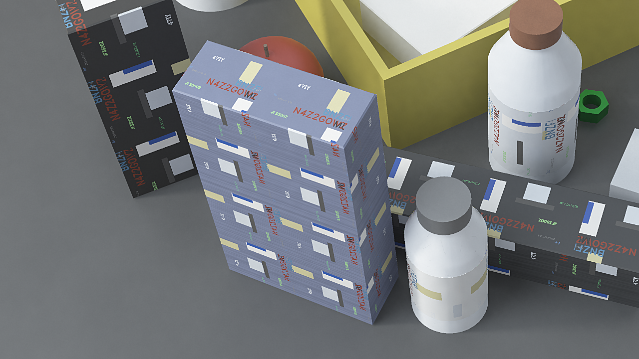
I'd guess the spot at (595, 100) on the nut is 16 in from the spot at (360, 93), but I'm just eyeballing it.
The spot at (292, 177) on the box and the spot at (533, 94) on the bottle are 6.3 in apart.
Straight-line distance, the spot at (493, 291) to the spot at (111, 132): 10 in.
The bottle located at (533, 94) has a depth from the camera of 29.6 in.
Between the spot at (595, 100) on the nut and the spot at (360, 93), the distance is 10.1 in.
